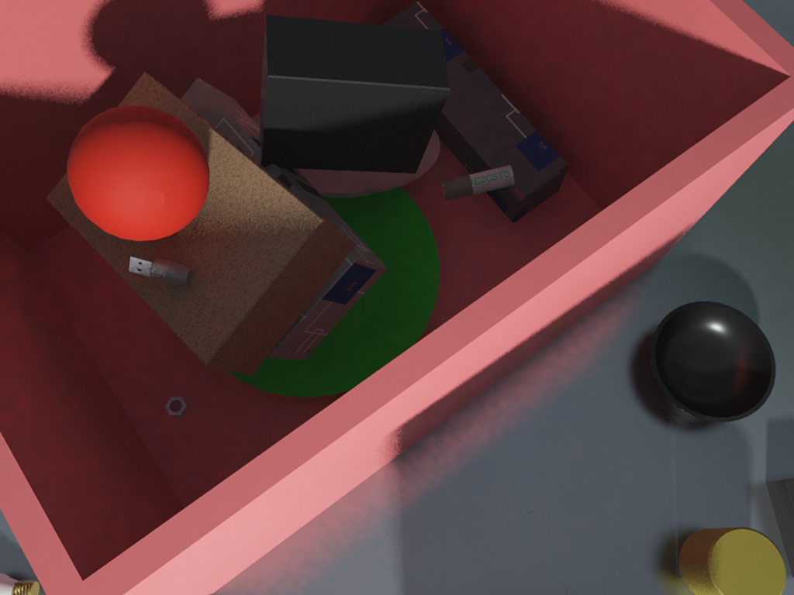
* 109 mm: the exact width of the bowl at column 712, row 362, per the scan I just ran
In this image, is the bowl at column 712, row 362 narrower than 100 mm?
nope
